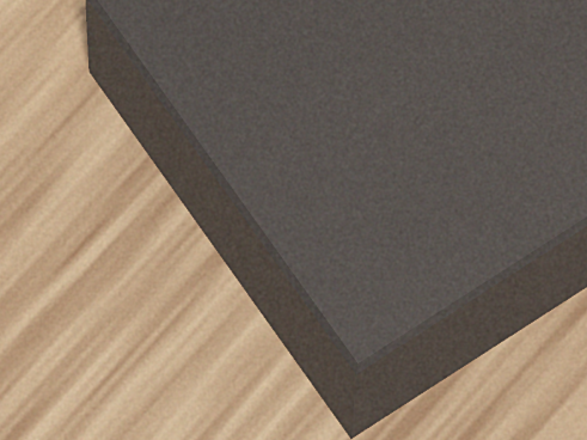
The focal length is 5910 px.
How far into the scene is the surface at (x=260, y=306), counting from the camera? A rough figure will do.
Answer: Its depth is about 73 cm.
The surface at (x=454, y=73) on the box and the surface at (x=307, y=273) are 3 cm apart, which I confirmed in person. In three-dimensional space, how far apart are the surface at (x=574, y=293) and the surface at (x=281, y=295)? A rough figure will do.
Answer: It comes to 4 cm.
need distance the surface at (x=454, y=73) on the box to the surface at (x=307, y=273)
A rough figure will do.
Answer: 3 cm
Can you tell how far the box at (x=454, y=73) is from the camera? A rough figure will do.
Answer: That's 69 cm.
